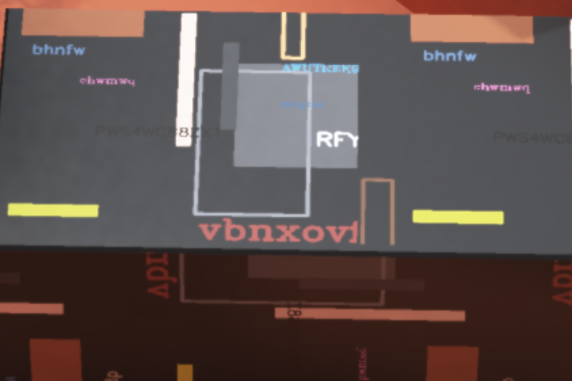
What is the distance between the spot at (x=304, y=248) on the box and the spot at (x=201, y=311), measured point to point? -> 0.026 m
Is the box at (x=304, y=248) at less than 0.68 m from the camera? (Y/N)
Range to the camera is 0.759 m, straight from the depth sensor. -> N
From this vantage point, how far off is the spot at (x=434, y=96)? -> 0.785 m
